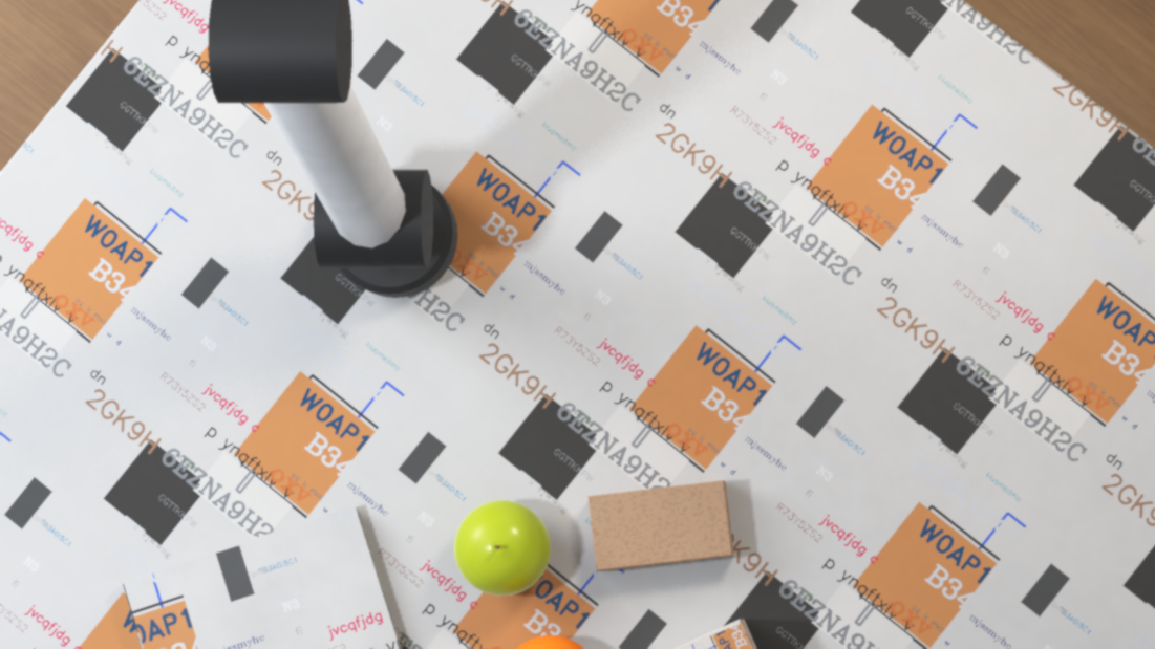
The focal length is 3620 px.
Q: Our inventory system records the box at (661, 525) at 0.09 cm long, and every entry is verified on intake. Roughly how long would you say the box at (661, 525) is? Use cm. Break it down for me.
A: 0.09 cm can't be right, so I'll go by the picture.
Depth ≈ 228.0 cm
Endpoints: (592, 534), (729, 518)
Size in pixels = √((729 − 592)² + (534 − 518)²) = 138 px
Actual size = depth × size in pixels / focal length = 228.0 × 138 / 3620 = 8.7 cm
